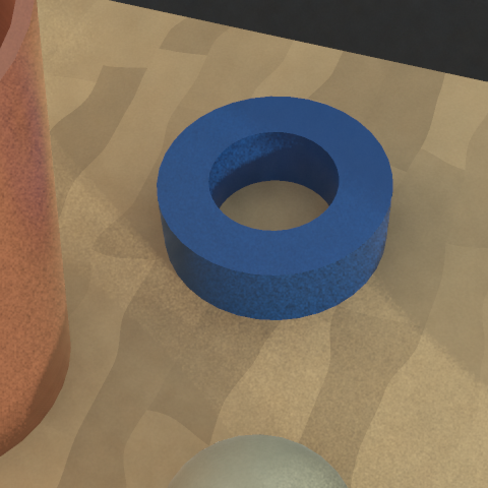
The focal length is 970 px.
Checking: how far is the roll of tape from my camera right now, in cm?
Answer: 22.5
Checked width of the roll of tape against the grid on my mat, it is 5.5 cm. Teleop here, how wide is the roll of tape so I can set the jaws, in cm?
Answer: 5.5
